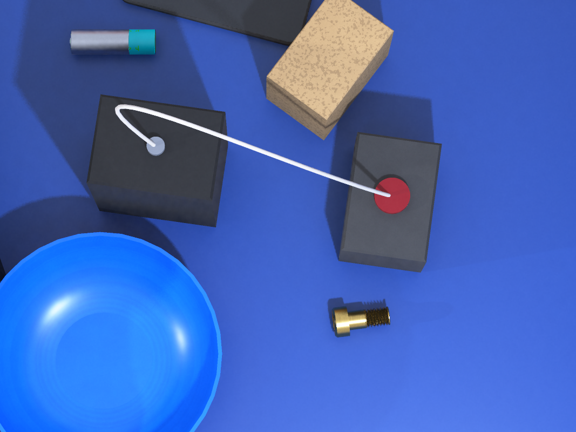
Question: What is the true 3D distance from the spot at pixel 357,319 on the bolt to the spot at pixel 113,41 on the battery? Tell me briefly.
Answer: Somewhere around 0.31 meters.

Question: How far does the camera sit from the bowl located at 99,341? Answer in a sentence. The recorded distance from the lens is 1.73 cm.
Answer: That 1.73 cm doesn't fit this picture. I'd estimate 1.73 meters.

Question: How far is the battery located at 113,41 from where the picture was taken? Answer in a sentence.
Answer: I'd say 1.75 meters.

